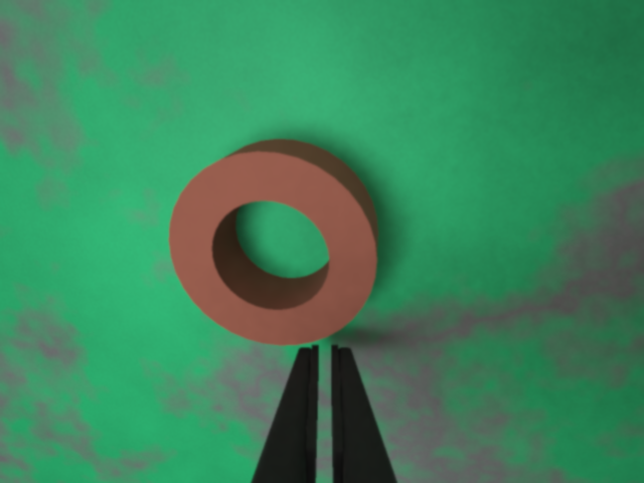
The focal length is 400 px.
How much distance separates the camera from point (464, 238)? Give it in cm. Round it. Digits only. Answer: 12
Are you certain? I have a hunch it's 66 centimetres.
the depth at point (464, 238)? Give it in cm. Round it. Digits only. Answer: 12
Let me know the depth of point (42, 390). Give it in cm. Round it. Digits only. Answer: 17
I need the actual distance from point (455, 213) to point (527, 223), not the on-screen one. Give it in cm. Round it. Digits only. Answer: 2
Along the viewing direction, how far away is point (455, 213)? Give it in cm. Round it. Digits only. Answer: 11
